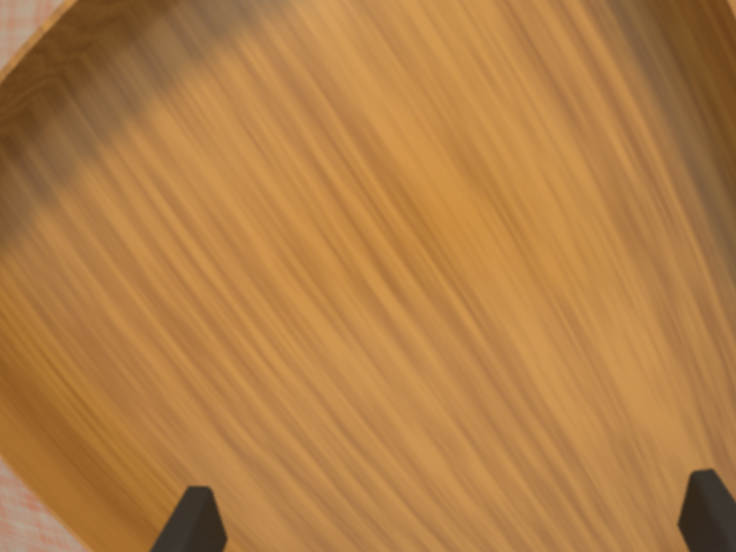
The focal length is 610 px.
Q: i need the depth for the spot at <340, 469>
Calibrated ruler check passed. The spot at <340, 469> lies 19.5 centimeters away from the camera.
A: 19.5 centimeters
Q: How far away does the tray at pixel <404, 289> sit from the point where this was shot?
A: 17 centimeters
